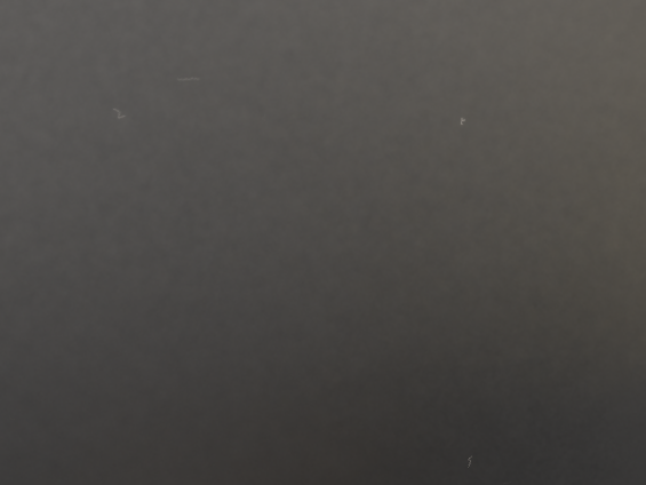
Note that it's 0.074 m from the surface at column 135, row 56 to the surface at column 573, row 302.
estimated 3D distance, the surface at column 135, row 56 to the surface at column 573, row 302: 0.074 m
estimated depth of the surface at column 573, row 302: 0.251 m
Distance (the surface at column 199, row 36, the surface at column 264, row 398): 0.058 m
